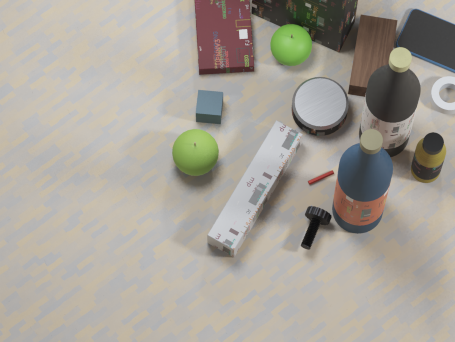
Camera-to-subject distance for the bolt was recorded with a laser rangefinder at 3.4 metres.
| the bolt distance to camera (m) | 3.4 |
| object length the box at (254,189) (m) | 0.25 |
